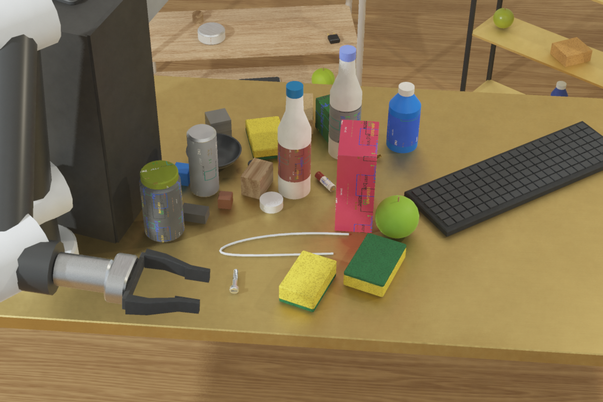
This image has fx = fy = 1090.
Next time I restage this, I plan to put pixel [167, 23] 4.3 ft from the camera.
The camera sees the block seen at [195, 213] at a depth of 6.3 ft.
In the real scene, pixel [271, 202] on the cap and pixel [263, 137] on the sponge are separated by 0.6 ft, point to point.
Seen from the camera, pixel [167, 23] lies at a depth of 11.3 ft.
